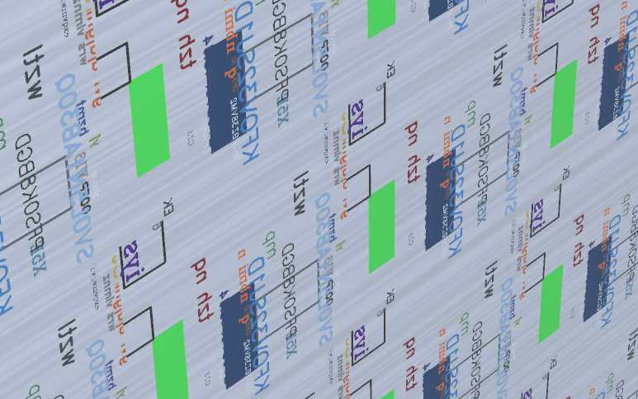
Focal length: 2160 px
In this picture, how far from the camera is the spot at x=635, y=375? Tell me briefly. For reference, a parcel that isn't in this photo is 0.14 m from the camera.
Around 0.541 m.
